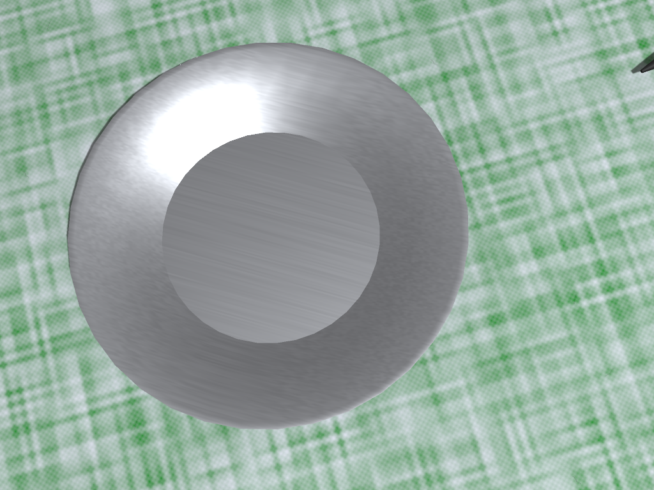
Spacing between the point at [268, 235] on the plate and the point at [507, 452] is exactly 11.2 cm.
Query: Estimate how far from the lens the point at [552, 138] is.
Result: approximately 32.2 cm
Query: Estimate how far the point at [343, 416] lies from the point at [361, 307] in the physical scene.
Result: approximately 3.8 cm
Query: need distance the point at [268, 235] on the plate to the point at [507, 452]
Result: 11.2 cm
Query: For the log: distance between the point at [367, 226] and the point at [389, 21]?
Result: approximately 8.4 cm
